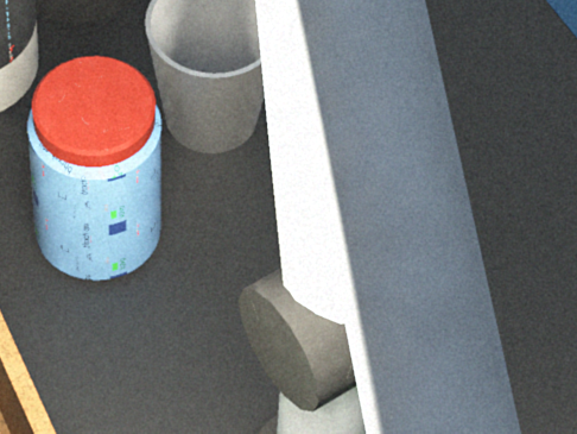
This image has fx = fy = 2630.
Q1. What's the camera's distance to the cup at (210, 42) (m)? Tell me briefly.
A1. Close to 1.54 metres.

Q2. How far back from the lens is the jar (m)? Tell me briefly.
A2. 1.39 metres.

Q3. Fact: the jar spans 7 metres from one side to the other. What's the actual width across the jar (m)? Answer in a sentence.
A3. Roughly 0.07 metres. The 7 metres figure must have the wrong number or unit.

